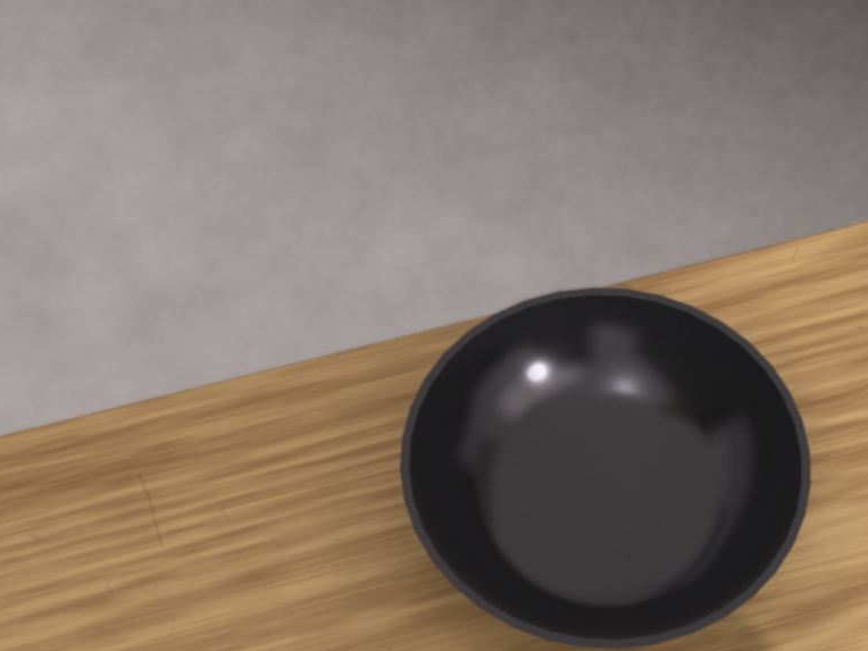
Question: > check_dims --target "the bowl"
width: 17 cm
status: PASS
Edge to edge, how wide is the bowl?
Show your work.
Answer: Physical size = 17.0 cm (as stated)
No estimate is needed, so the answer is 17.0 cm.
